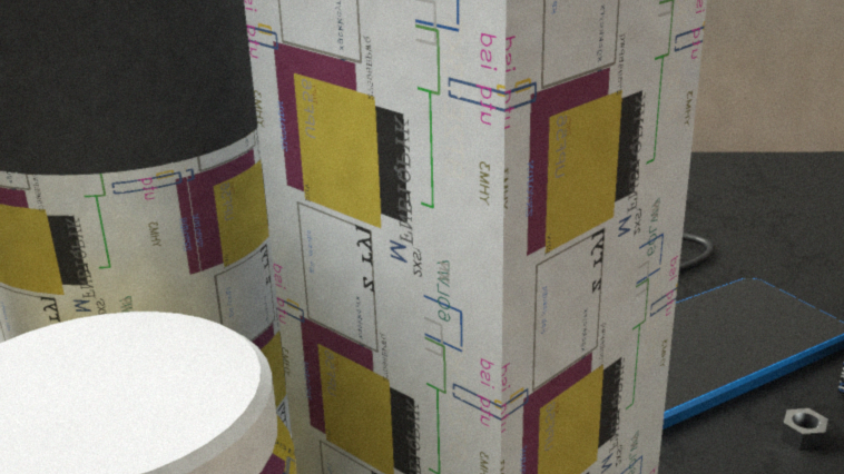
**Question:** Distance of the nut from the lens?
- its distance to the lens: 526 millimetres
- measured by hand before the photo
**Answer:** 526 millimetres.

